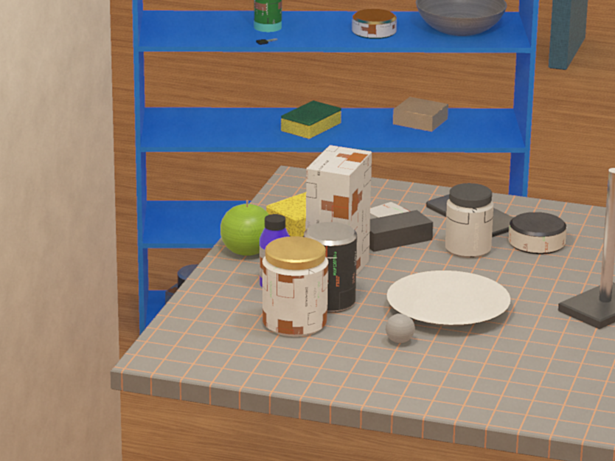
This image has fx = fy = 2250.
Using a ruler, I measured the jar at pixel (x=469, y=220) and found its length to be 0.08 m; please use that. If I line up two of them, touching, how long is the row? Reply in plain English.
Going by the figure you gave, it's 0.16 m.

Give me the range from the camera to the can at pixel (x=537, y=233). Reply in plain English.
2.43 m from the camera.

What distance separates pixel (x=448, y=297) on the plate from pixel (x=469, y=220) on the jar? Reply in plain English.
0.11 m

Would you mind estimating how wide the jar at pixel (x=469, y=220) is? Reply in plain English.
0.05 m

